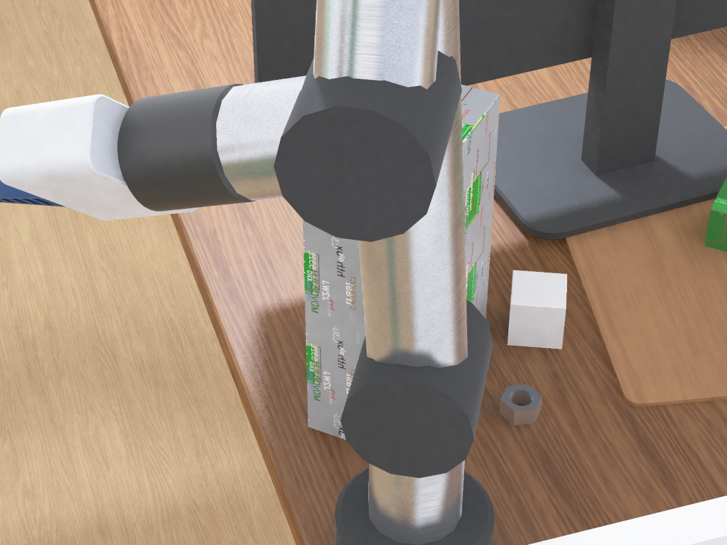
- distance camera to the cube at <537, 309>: 117 cm
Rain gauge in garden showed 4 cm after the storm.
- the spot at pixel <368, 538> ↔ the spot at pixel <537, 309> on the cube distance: 25 cm
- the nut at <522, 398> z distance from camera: 115 cm
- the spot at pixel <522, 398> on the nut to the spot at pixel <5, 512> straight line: 125 cm
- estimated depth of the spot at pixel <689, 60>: 151 cm
